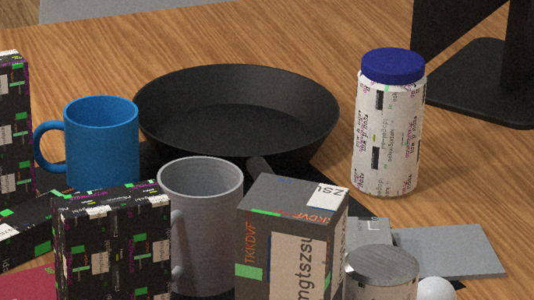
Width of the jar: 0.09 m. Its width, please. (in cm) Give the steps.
Actual size = 9.0 cm (your figure)
So the width is 9.0 cm.
